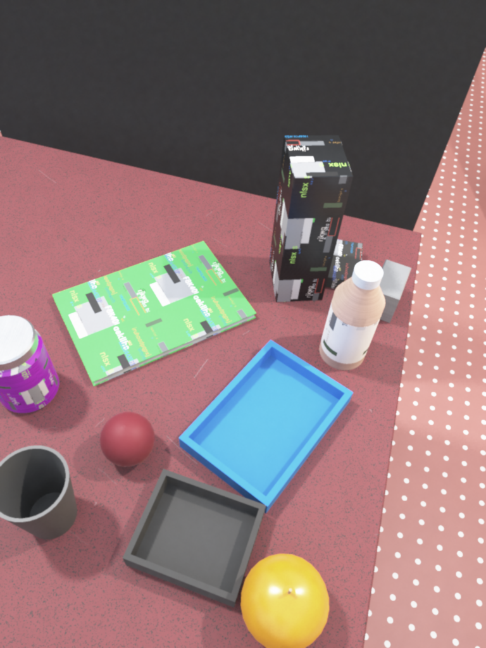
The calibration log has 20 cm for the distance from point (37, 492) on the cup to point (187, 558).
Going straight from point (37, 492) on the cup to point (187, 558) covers 20 cm.
